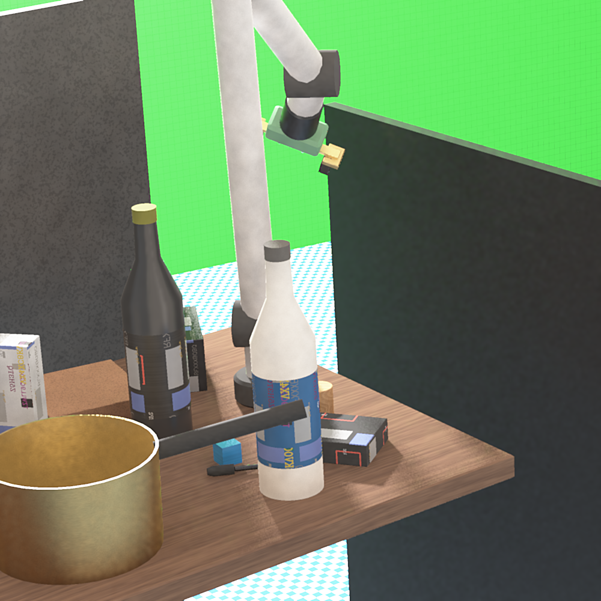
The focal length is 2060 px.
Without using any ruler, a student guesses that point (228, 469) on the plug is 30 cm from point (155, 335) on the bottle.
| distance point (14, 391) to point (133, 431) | 16 cm |
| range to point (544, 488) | 273 cm |
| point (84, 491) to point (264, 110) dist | 363 cm |
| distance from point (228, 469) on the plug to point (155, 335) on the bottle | 19 cm |
